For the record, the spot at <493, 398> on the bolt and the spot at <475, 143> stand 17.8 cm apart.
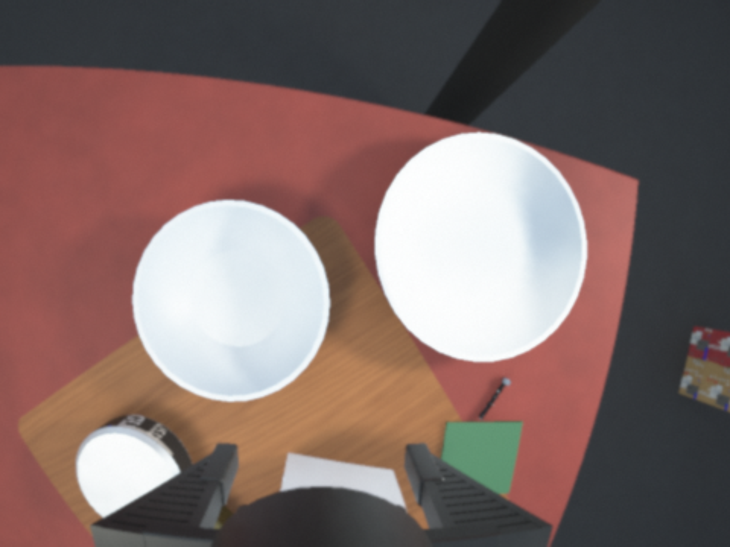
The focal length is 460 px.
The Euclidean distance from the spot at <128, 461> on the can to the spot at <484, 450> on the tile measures 25.4 cm.
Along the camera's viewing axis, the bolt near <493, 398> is 31.7 cm out.
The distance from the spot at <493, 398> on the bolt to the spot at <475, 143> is 17.8 cm.
